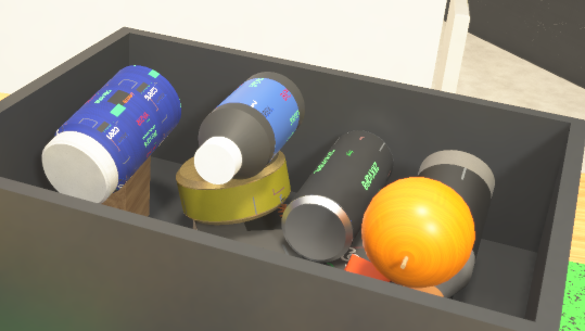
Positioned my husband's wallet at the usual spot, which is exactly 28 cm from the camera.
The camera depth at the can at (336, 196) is 65 cm.
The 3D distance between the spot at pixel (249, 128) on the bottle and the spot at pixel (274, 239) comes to 10 cm.
